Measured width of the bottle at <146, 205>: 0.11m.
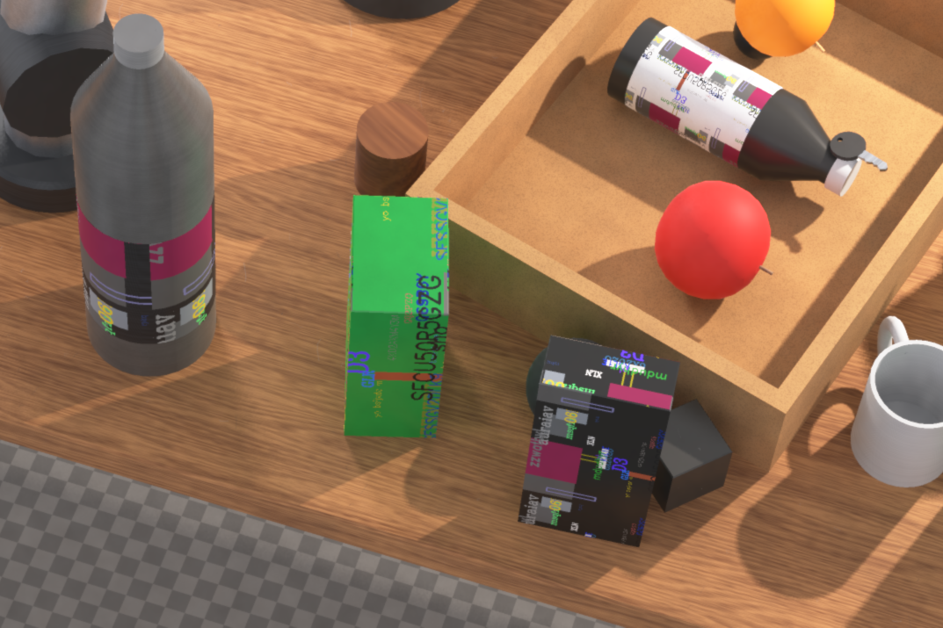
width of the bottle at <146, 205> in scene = 0.11m
